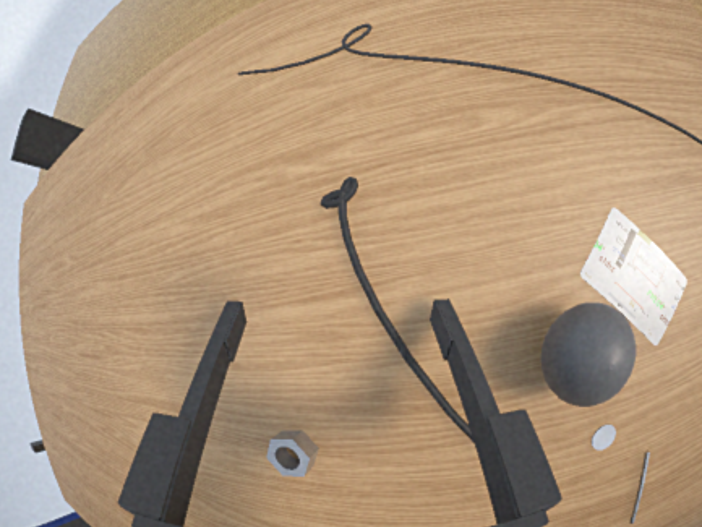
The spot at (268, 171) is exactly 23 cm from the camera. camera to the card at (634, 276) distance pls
about 14.5 cm
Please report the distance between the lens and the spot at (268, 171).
23 cm
